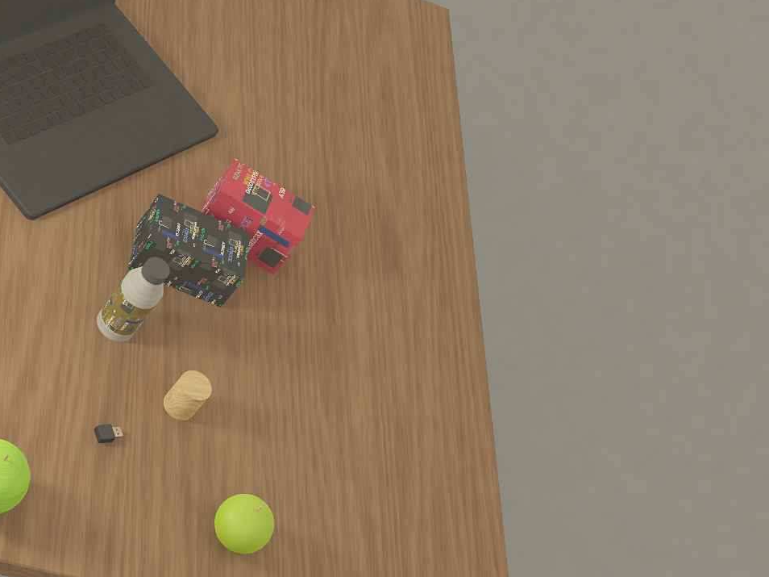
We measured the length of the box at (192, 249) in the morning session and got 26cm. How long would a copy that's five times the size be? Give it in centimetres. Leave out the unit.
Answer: 130
